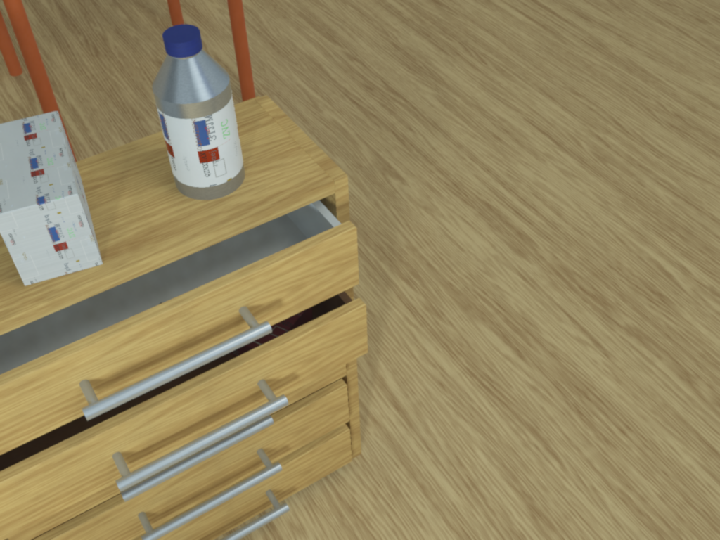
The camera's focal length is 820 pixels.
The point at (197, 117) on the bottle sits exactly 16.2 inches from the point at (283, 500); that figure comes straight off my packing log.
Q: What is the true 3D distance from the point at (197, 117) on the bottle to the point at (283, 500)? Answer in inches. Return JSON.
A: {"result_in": 16.2}
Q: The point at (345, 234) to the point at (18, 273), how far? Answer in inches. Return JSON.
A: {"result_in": 8.2}
